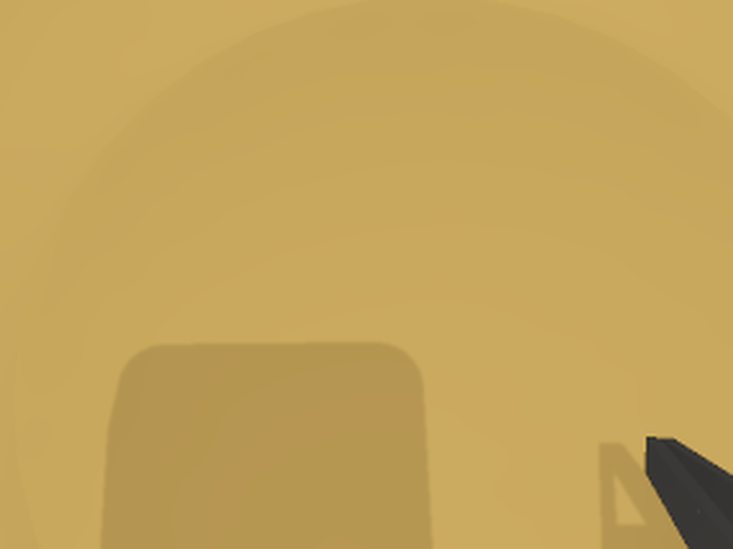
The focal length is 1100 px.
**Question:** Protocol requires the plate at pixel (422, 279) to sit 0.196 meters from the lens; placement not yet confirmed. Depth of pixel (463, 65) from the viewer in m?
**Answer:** 0.178

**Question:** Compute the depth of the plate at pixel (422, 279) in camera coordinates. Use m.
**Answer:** 0.166

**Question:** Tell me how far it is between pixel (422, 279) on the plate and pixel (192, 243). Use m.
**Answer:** 0.036

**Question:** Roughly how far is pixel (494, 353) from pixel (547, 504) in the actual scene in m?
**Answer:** 0.022

